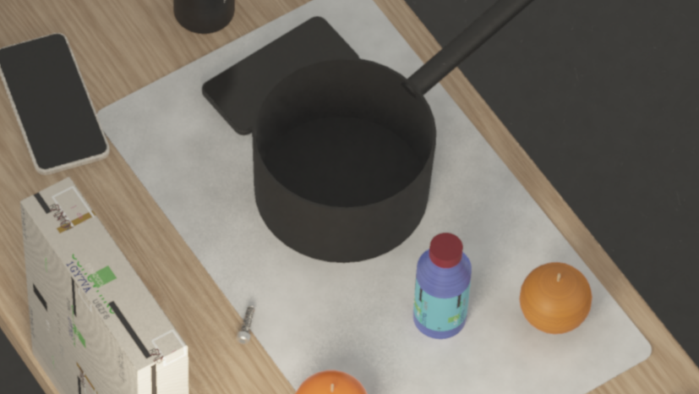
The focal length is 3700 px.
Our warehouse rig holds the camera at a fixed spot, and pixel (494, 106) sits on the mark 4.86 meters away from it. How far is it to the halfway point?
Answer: 2.43 meters
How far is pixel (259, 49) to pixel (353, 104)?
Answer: 0.12 meters
